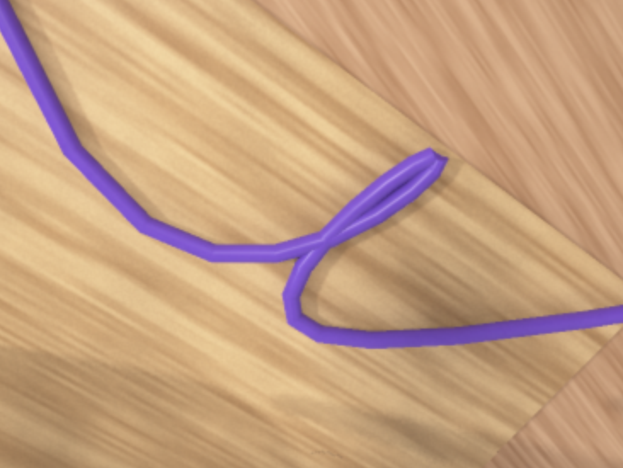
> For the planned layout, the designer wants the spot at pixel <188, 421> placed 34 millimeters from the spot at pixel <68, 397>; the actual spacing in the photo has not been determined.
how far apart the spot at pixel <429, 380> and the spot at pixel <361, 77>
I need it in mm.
Approximately 89 millimeters.
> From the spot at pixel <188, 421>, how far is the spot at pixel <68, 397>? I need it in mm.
Approximately 36 millimeters.
